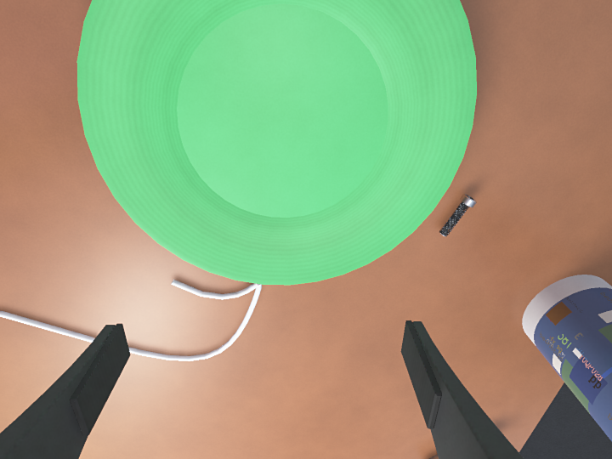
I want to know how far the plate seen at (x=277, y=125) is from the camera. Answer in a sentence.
The camera is 7.9 inches from the plate seen at (x=277, y=125).
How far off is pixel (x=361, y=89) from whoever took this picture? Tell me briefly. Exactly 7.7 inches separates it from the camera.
Based on your figure, 7.7 inches.
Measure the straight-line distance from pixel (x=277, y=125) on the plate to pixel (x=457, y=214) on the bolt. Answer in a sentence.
I get 4.8 inches.
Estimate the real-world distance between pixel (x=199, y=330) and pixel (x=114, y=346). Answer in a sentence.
I get 5.8 inches.
